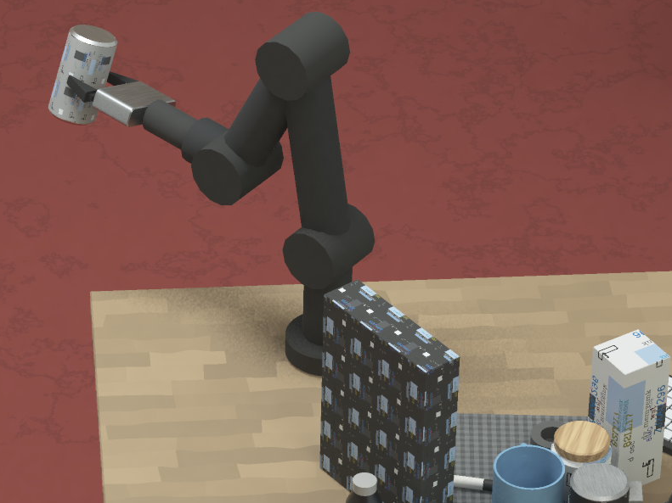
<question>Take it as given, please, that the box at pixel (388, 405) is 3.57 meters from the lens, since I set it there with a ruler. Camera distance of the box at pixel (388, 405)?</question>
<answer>3.57 meters.</answer>
